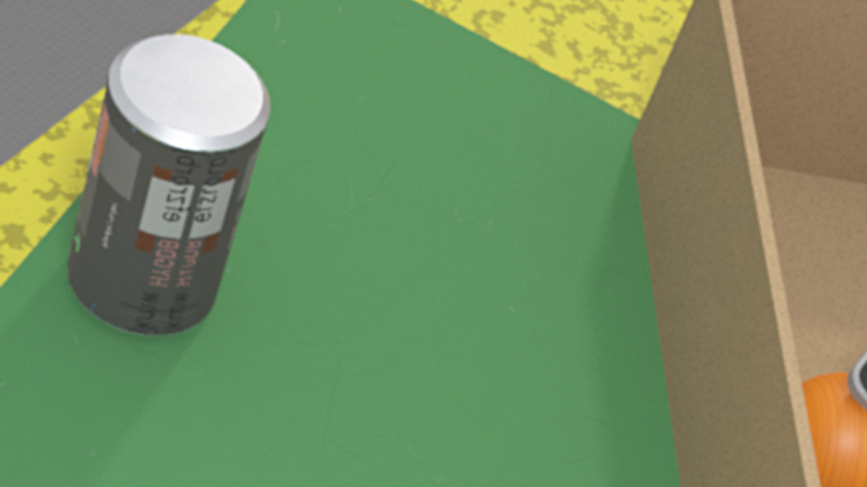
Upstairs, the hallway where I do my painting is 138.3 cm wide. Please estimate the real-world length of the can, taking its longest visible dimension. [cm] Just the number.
13.1
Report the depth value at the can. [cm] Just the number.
101.8
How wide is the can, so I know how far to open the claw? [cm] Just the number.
6.4
